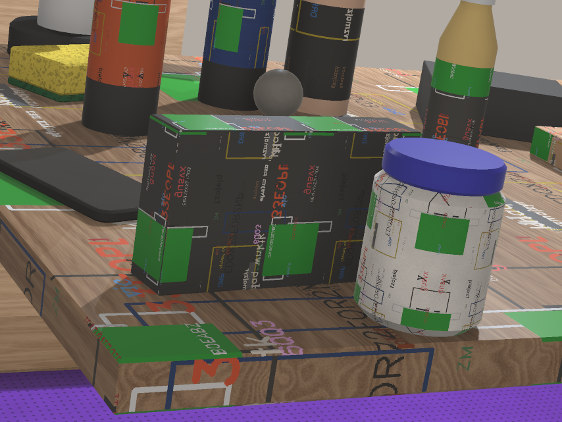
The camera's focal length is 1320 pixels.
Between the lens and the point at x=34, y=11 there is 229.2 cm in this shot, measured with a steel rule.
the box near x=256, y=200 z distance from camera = 74.3 cm
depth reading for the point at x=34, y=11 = 229.2 cm
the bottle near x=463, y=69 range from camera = 107.9 cm
